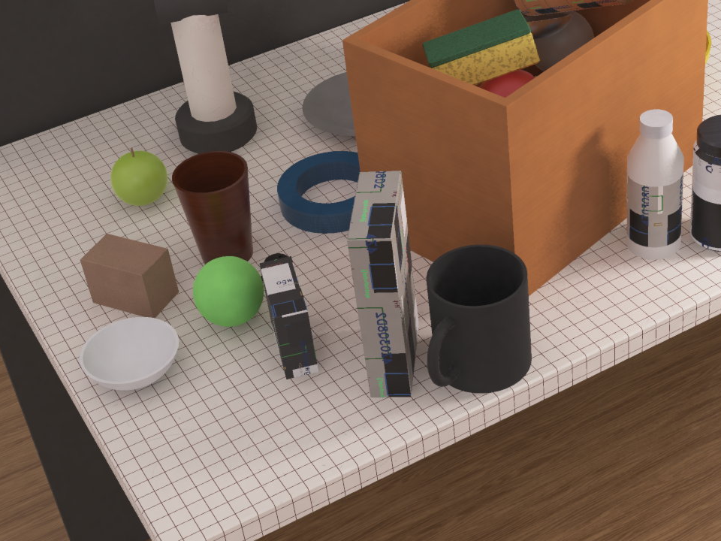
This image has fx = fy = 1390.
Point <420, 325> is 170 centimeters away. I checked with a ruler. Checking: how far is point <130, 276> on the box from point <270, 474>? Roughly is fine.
35 centimeters.
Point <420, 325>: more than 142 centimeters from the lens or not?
Yes.
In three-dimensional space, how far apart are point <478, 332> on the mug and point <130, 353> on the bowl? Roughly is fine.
45 centimeters.
